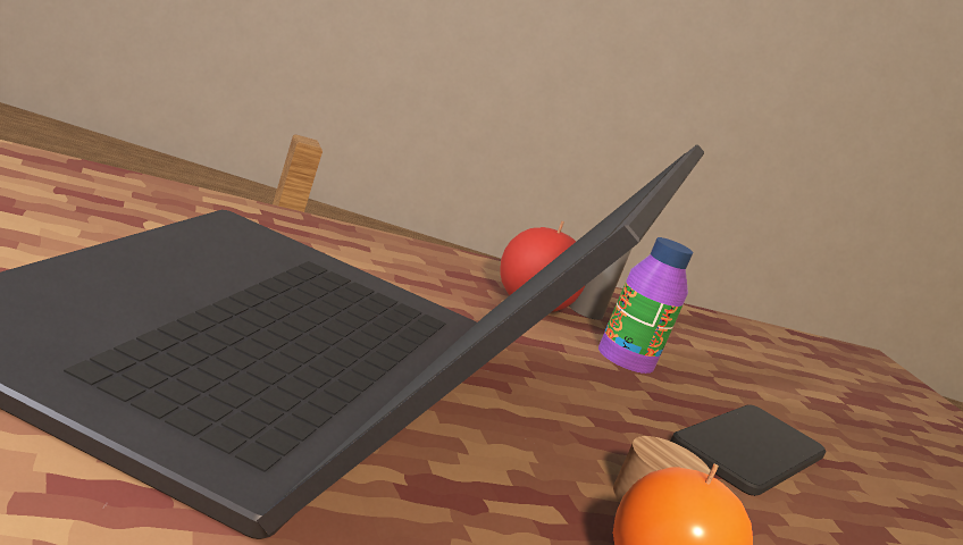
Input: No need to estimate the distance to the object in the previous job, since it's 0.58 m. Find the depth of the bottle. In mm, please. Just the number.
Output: 764
